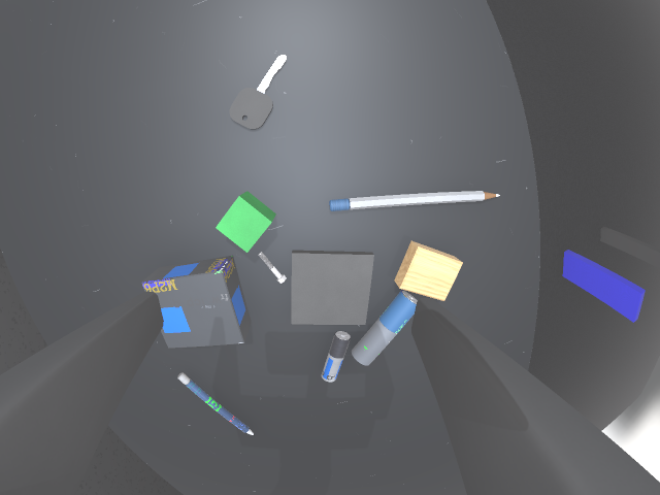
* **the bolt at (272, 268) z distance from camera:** 218 millimetres.
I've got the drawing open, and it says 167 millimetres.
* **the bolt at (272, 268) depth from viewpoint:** 167 millimetres.
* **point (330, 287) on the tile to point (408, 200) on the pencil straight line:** 68 millimetres.
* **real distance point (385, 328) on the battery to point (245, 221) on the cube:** 105 millimetres.
